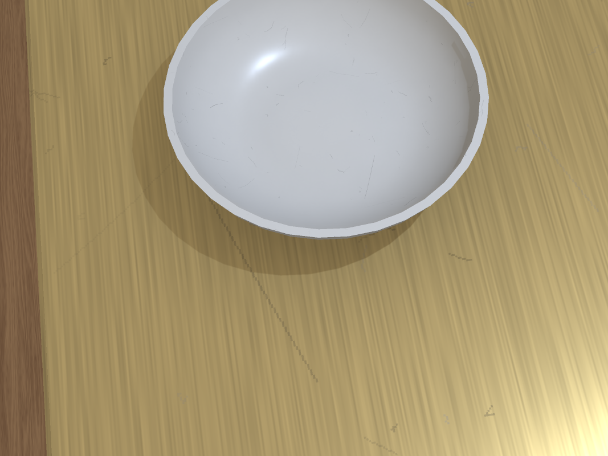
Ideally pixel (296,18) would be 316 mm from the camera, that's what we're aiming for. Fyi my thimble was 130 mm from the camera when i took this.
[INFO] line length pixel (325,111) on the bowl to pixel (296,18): 38 mm
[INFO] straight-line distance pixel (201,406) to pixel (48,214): 91 mm
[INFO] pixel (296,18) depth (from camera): 427 mm
